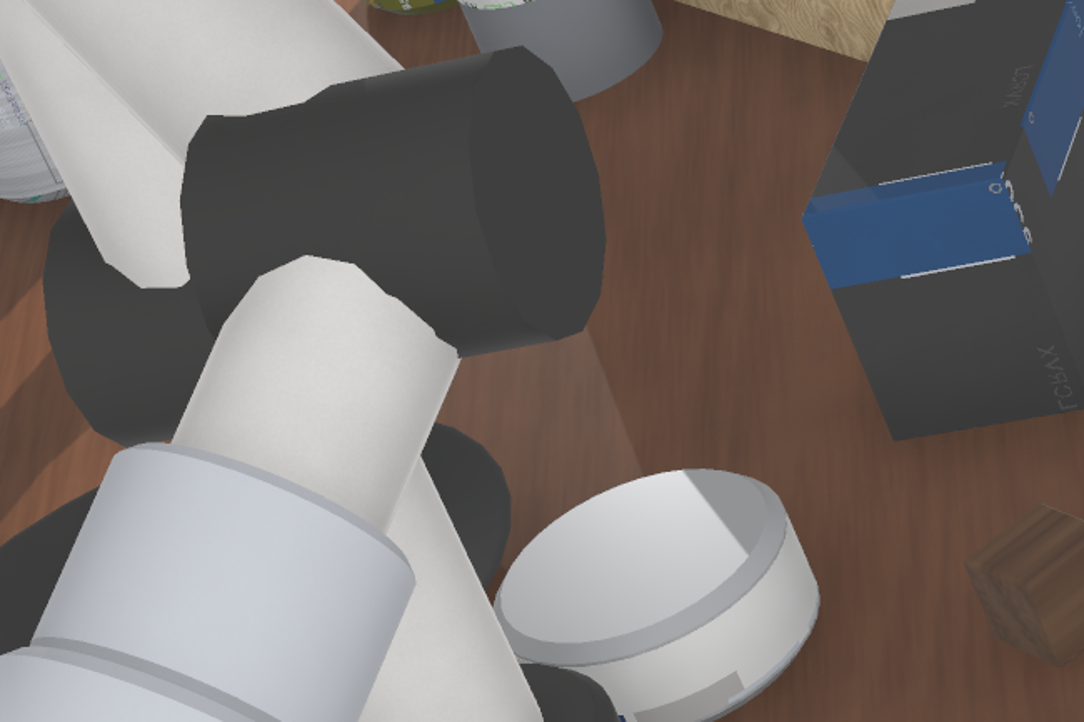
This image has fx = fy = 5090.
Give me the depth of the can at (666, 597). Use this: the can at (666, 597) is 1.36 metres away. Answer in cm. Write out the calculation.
Depth = 136.0 cm (given)
So the depth is 136.0 cm.
